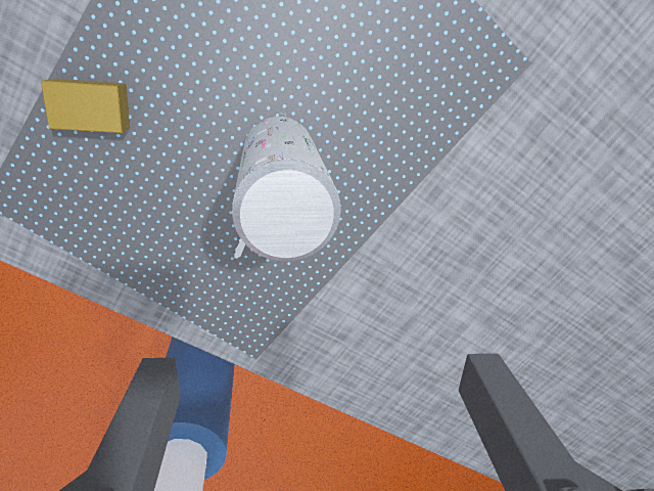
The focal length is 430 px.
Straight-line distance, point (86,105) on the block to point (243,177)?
152 millimeters or so.

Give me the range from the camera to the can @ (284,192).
I'd estimate 198 millimeters.

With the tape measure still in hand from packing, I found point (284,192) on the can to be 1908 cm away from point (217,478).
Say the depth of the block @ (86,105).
Looks like 271 millimeters.

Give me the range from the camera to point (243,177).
Its depth is about 200 millimeters.

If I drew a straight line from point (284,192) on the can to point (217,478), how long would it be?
About 1908 millimeters, going by the photo. Is 1908 cm a typo?

